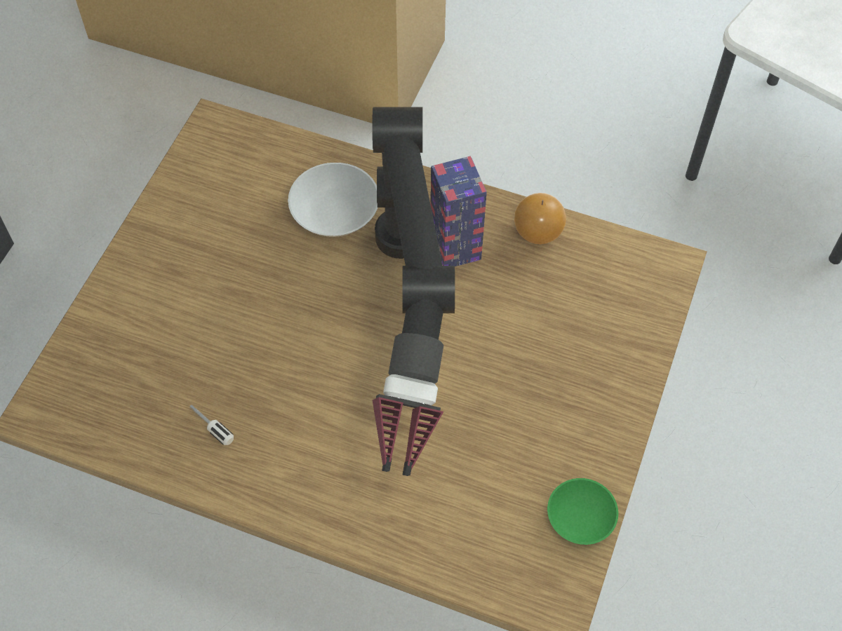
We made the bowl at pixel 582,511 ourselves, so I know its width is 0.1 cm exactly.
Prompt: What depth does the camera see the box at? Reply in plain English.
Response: 1.82 m, roughly.

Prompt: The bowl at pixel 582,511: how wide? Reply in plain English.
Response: That 0.1 cm doesn't fit this picture. I'd estimate 0.1 m.

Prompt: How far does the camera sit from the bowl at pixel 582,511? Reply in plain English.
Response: Close to 1.73 m.

